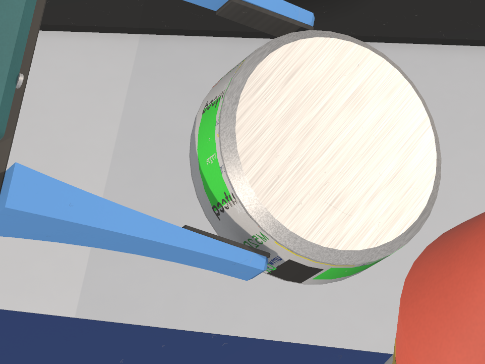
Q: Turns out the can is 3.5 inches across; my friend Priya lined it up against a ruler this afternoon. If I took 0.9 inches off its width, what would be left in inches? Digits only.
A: 2.6
